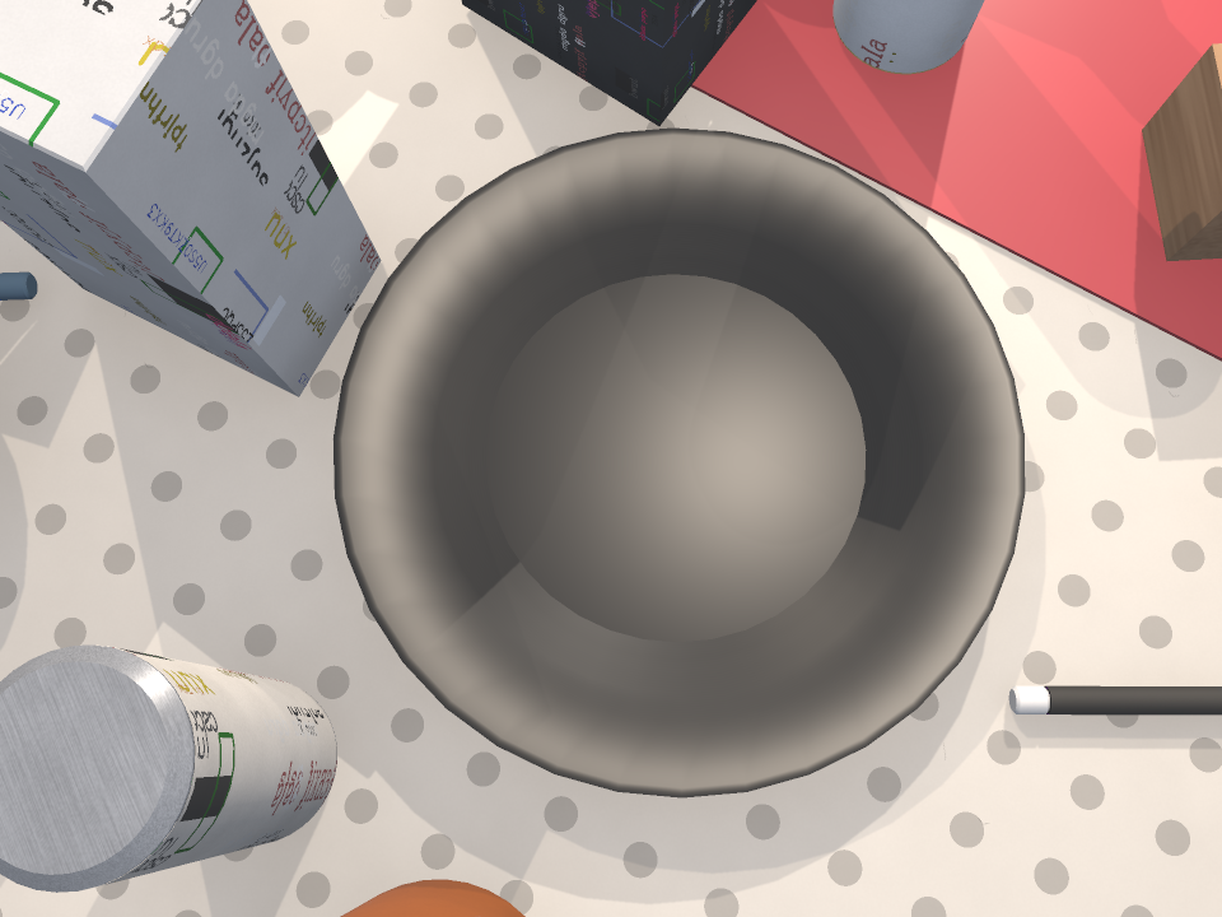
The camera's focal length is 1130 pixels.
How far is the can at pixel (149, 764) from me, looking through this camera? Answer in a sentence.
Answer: The range from the camera to the can at pixel (149, 764) is 0.246 metres.
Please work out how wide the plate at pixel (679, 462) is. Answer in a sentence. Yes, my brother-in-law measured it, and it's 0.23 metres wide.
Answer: Edge to edge, the plate at pixel (679, 462) spans 0.23 metres.
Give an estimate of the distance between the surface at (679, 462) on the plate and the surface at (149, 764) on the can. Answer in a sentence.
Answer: The surface at (679, 462) on the plate and the surface at (149, 764) on the can are 0.204 metres apart.
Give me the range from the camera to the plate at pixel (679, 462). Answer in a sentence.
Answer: The scene depth at the plate at pixel (679, 462) is 0.394 metres.
